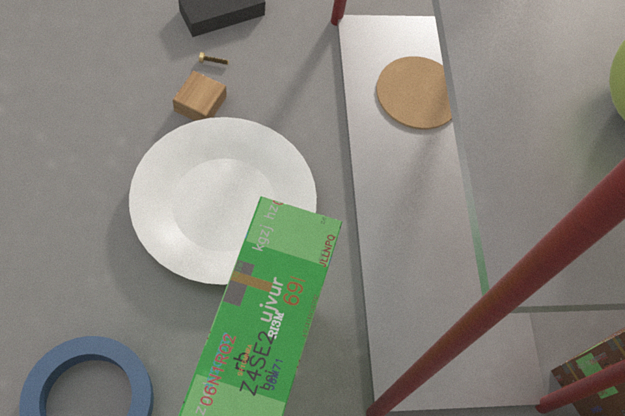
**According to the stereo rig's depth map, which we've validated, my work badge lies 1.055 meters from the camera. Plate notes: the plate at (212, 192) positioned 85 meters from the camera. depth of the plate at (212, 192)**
85 meters can't be right. It looks like about 0.704 meters.

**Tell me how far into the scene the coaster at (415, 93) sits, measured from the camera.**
Around 0.767 meters.

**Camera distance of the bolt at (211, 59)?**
Around 0.769 meters.

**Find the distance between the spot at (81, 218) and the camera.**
Around 0.683 meters.

